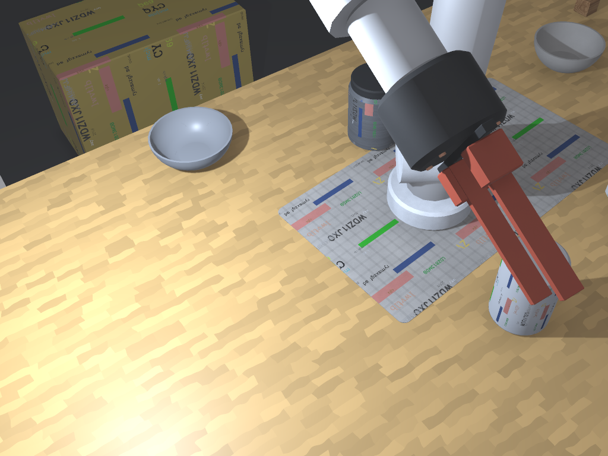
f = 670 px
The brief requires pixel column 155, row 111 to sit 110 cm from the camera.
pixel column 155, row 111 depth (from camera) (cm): 223.6
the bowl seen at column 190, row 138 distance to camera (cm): 107.3
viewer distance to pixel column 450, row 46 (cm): 69.7
